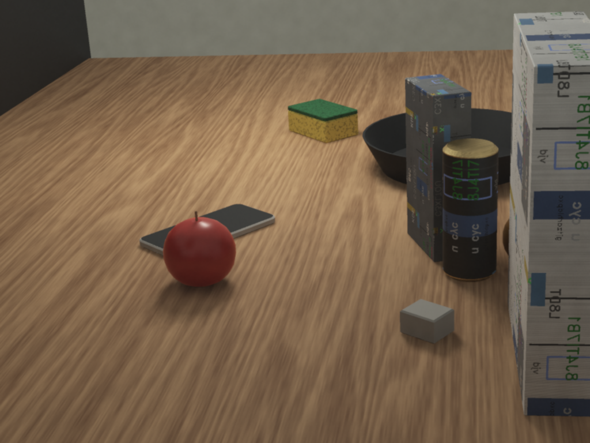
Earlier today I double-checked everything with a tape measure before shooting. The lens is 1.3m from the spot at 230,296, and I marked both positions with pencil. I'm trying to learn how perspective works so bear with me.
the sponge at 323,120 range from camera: 1.871m.
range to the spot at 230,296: 1.3m.
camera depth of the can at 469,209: 1.26m.
